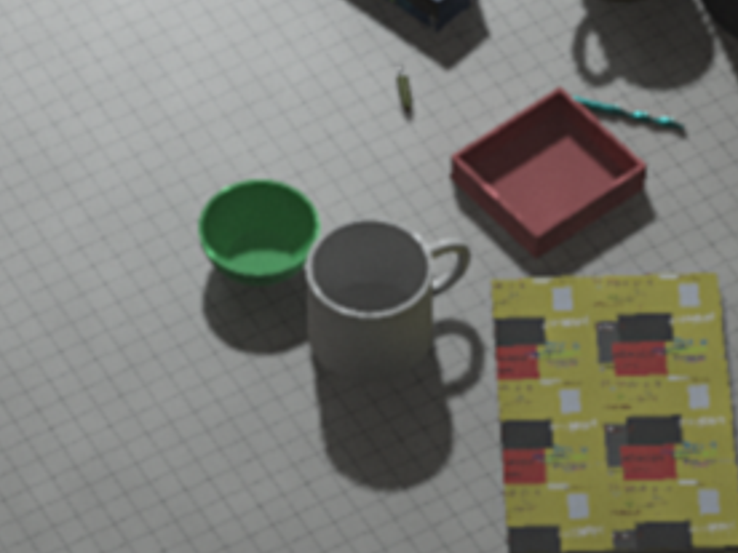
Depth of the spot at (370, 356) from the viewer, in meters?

Somewhere near 3.65 m.

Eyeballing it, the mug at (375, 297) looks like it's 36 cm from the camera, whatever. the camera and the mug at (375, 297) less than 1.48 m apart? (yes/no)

No

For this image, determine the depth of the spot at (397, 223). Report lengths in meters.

That's 3.67 m.

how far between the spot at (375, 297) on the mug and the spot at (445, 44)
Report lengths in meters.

That's roughly 0.25 m.

